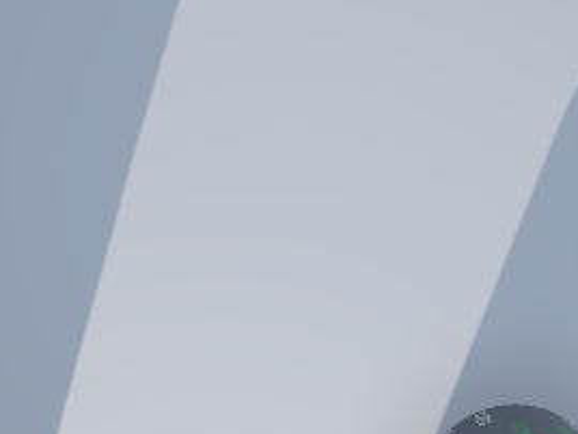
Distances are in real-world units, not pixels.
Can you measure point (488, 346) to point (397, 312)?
around 3.9 centimeters
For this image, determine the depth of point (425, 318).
around 30.5 centimeters
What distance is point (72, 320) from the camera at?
around 31.7 centimeters
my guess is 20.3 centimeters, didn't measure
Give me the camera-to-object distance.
around 31.7 centimeters
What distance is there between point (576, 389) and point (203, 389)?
around 15 centimeters
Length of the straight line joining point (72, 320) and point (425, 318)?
around 14.1 centimeters
